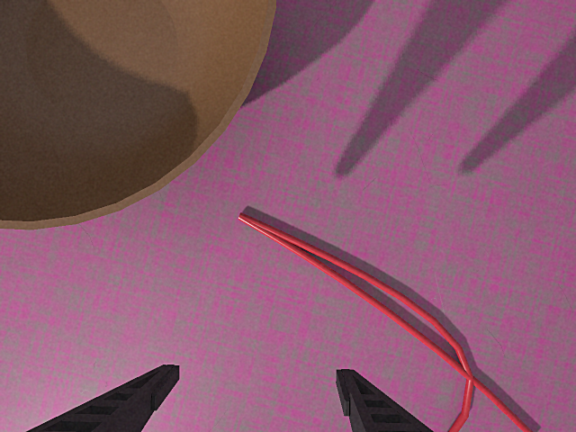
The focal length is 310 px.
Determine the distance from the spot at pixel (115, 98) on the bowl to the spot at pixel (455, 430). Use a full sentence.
Taking depth into account, the spot at pixel (115, 98) on the bowl and the spot at pixel (455, 430) are 24.7 centimetres apart.

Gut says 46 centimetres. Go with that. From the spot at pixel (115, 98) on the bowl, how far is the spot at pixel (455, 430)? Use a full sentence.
As the crow flies, the spot at pixel (115, 98) on the bowl to the spot at pixel (455, 430) is 24.7 centimetres.

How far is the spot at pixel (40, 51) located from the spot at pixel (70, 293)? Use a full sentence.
From the spot at pixel (40, 51) to the spot at pixel (70, 293) it is 12.6 centimetres.

